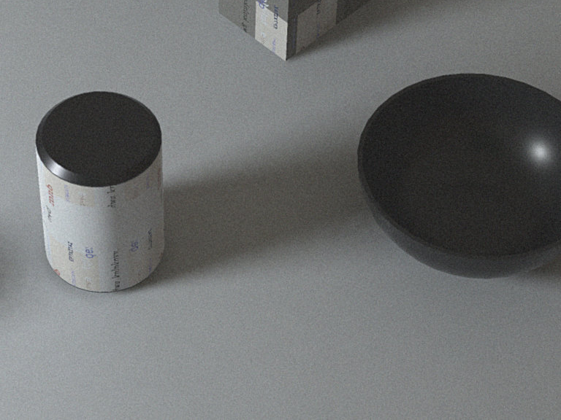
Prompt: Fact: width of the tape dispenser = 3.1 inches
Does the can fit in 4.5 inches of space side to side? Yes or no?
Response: yes

